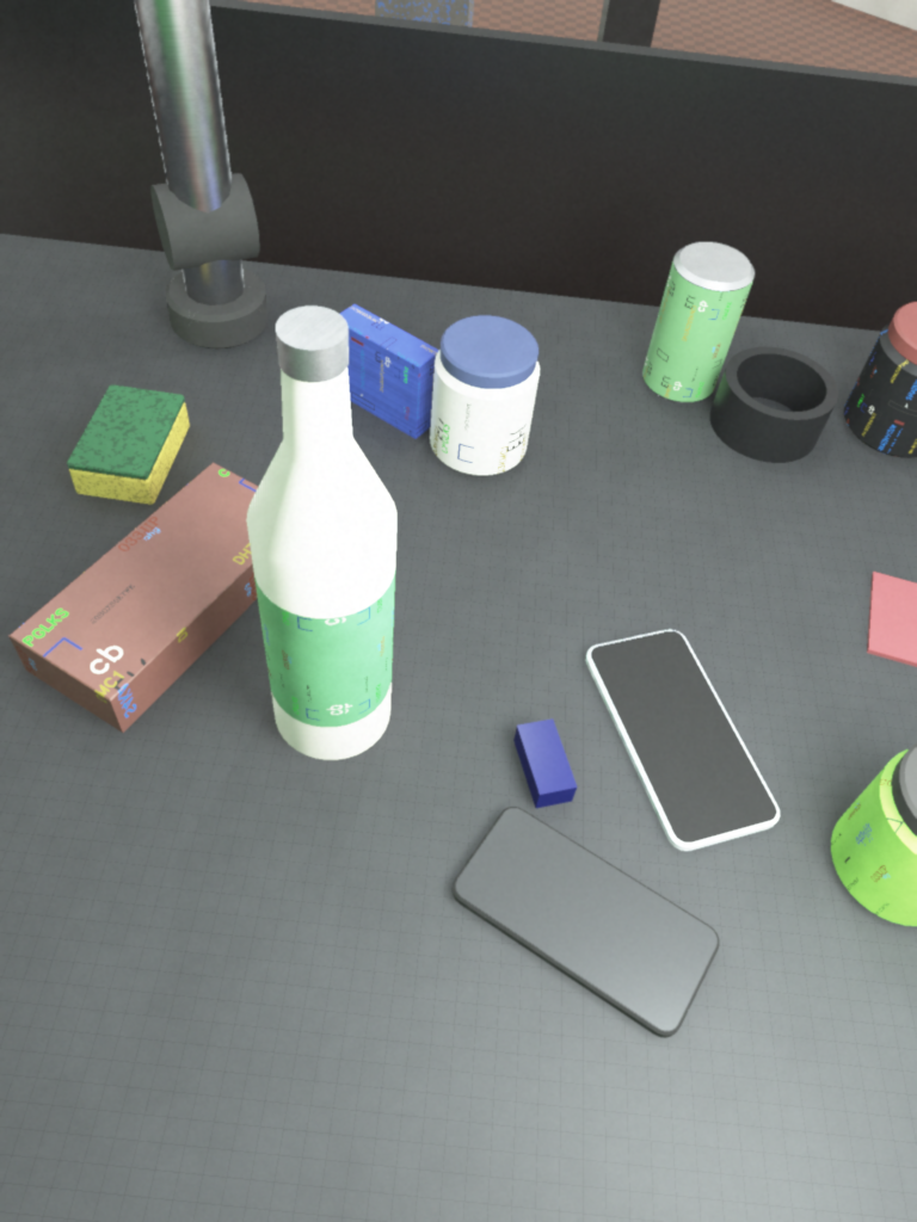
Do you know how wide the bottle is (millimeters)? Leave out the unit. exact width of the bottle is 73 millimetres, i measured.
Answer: 73
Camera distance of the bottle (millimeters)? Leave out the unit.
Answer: 469
